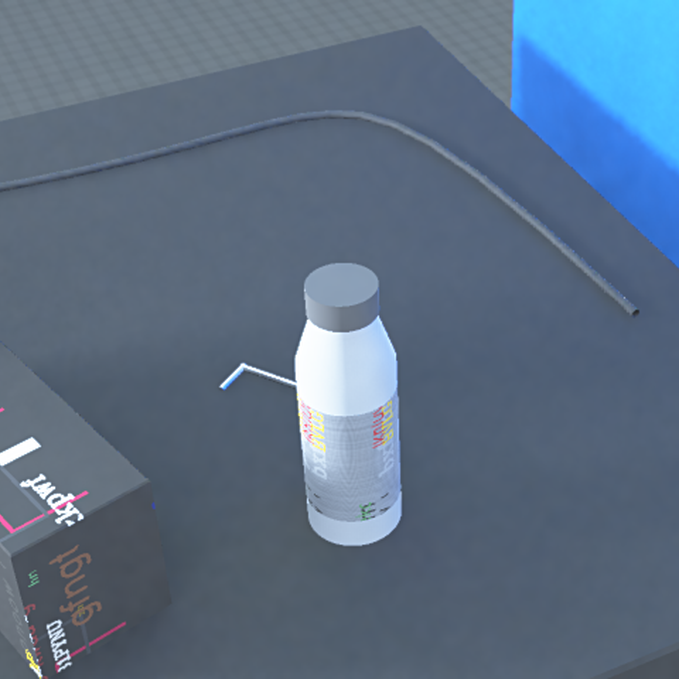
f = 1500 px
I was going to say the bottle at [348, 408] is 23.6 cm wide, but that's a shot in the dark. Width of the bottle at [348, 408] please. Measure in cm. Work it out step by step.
Distance from the camera ~ 63.1 cm
Endpoints: (299, 406), (396, 402)
Apparent span = sqrt((396 - 299)**2 + (406 - 402)**2) = 97 px
Actual span = distance from the camera * apparent span / focal length = 63.1 * 97 / 1500 = 4.1 cm
